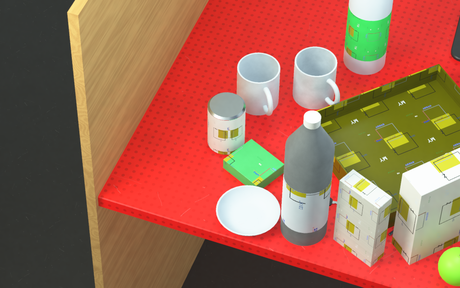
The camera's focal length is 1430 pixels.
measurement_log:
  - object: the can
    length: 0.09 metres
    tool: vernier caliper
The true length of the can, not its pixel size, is 0.09 metres.
